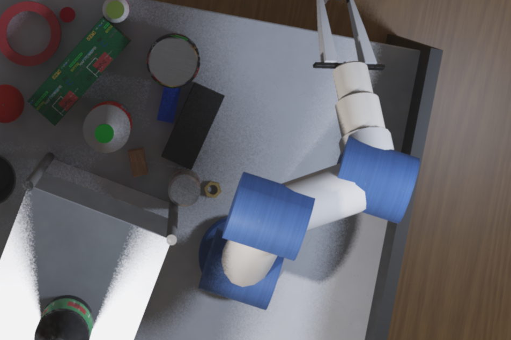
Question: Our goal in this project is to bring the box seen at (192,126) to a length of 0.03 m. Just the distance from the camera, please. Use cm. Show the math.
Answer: Actual size: about 13.5 cm
Edge pixels: (176, 162), (209, 89)
Size in the image = sqrt((209 - 176)^2 + (162 - 89)^2) = 80 px
Focal length: about 2610 px
Distance = focal length * actual size / size in the image = 2610 * 13.5 / 80 = 440.4 cm
